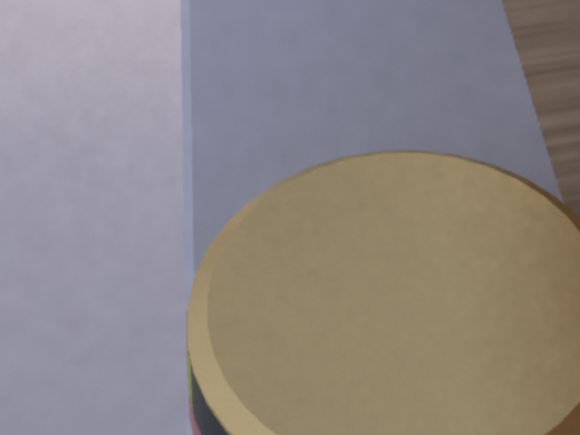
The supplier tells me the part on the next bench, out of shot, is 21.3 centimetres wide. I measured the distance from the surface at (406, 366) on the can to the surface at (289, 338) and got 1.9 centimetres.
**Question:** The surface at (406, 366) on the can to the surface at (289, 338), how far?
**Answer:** 1.9 centimetres

